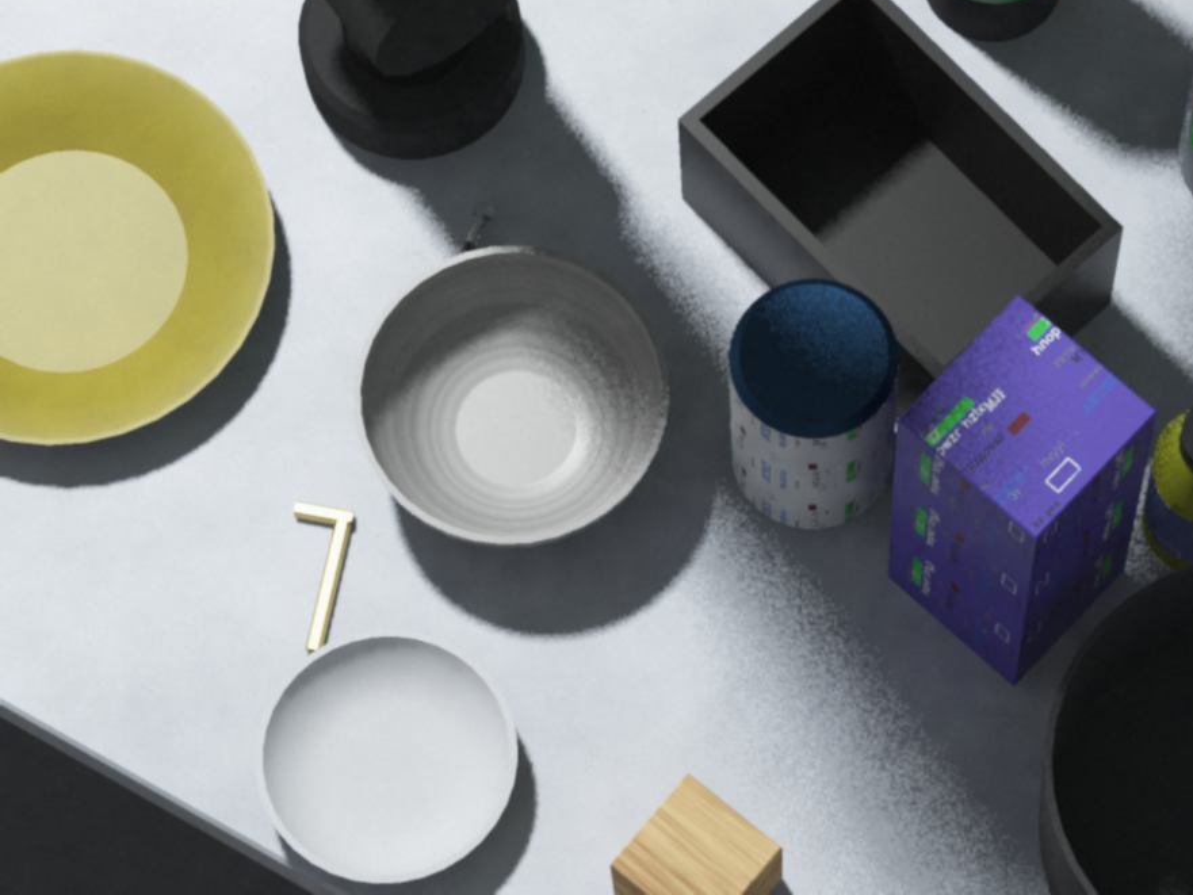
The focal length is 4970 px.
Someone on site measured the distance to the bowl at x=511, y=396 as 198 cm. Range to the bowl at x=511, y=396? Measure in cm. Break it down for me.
Depth ≈ 198.0 cm (given)
Answer: 198.0 cm
